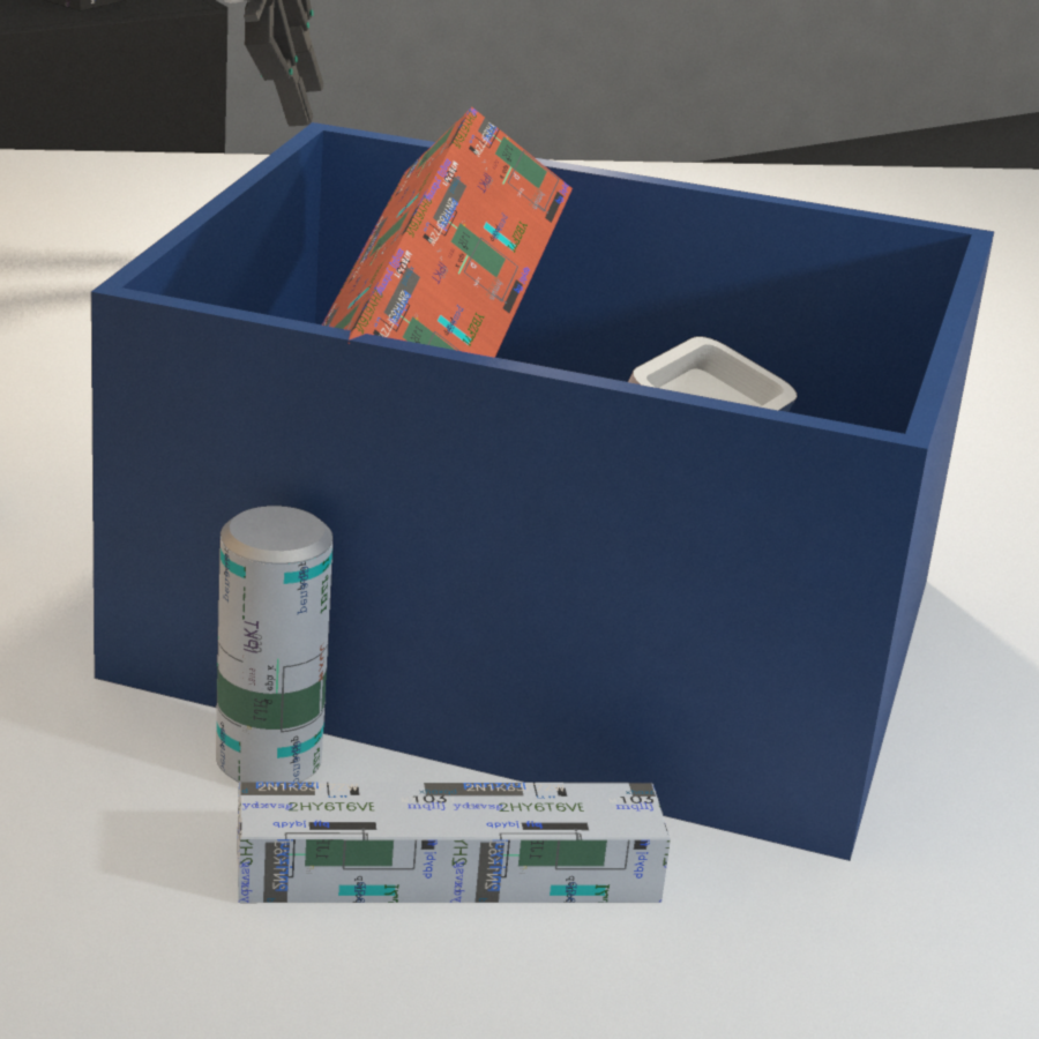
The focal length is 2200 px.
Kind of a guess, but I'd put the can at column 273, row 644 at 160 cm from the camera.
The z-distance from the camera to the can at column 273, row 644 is 104 cm.
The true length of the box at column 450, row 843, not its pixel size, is 20 cm.
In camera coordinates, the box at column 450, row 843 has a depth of 99 cm.
